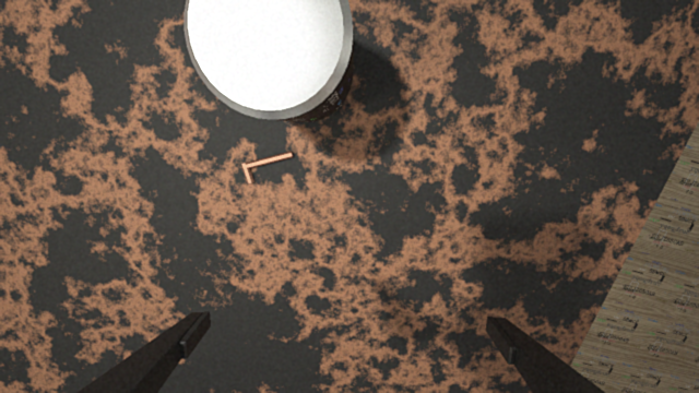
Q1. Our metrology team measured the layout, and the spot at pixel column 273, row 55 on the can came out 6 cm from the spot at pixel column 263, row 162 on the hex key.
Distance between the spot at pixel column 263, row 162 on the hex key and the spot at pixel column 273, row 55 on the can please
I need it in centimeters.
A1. 6 cm.

